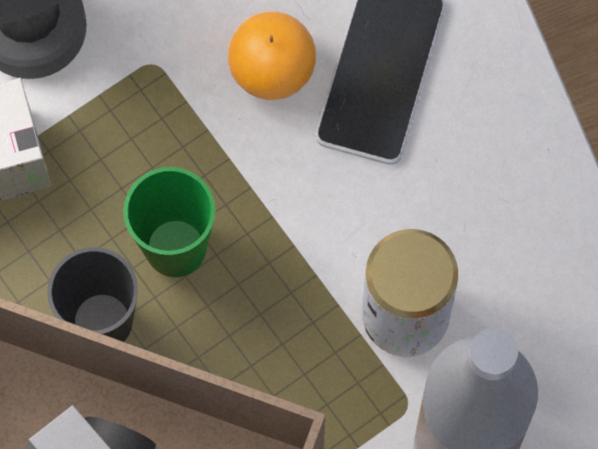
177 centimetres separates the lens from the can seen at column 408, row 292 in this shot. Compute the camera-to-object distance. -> 177 centimetres
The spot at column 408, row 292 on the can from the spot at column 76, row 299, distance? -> 26 centimetres
